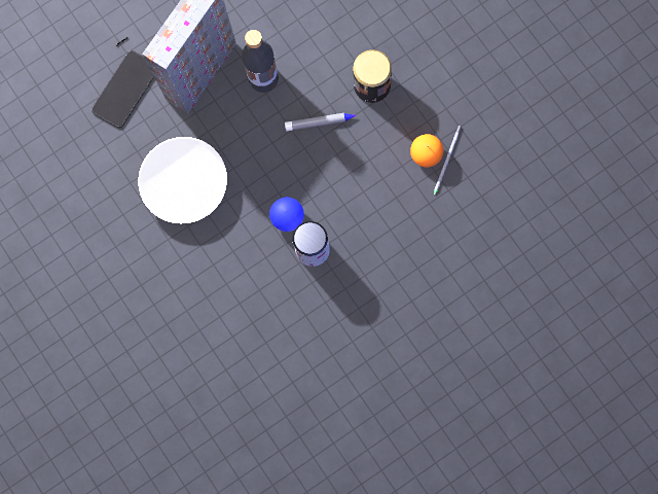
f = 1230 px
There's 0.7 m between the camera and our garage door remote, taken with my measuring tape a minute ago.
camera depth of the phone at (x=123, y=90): 2.47 m
